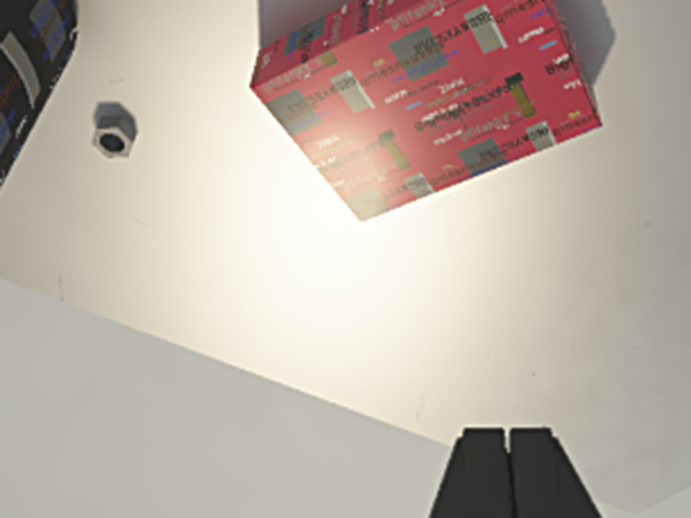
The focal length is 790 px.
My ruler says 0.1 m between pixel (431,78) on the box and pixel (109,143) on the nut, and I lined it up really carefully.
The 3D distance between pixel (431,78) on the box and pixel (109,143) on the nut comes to 0.1 m.
